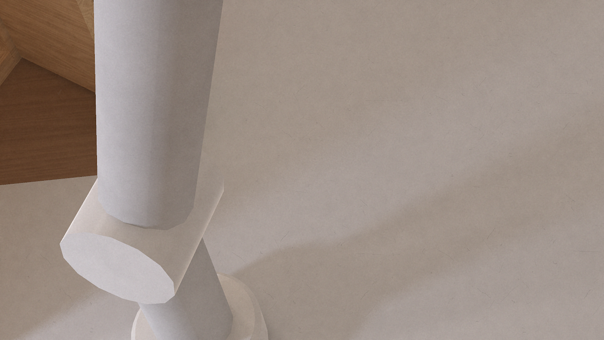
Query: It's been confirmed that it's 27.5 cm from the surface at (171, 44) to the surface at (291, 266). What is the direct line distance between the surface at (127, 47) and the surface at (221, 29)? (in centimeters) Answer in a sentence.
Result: In the real scene, the surface at (127, 47) and the surface at (221, 29) are separated by 39.8 cm, point to point.
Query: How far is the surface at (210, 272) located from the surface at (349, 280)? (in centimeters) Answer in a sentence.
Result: As the crow flies, the surface at (210, 272) to the surface at (349, 280) is 11 cm.
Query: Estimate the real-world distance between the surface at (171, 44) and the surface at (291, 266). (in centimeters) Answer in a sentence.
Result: The straight-line distance between the surface at (171, 44) and the surface at (291, 266) is 27.5 cm.
